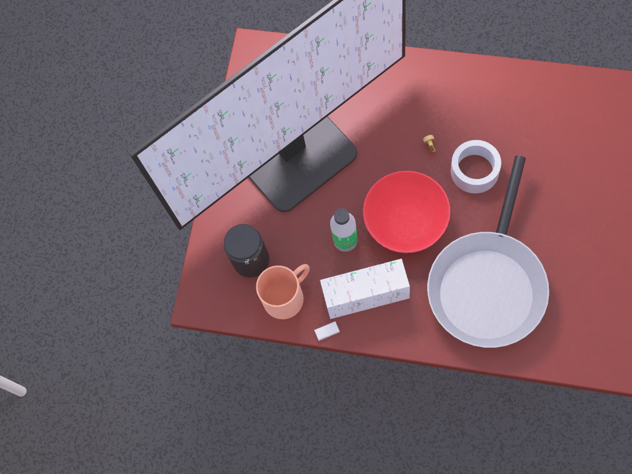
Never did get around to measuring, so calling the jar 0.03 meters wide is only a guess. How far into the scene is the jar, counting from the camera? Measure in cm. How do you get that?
Actual span ≈ 7.7 cm
Edges: (229, 259), (263, 242)
Span in pixels = √((263 - 229)² + (259 - 242)²) = 38 px
Focal length ≈ 960 px
Depth = focal length × actual span / span in pixels = 960 × 7.7 / 38 = 194.5 cm
